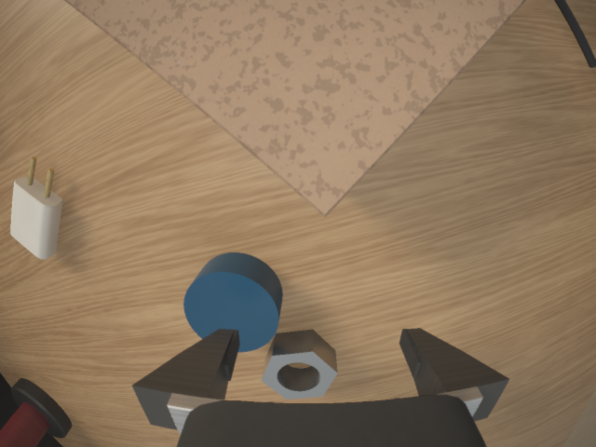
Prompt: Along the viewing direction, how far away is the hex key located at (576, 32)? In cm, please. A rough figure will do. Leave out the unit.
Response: 10

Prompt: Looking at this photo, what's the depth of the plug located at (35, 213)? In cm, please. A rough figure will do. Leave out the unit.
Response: 14

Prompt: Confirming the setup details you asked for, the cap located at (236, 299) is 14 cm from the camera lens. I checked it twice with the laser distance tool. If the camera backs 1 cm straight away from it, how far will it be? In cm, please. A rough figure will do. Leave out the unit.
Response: 15

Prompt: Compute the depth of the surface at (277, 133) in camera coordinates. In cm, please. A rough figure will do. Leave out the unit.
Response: 7

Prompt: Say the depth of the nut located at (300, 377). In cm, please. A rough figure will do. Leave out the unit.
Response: 17

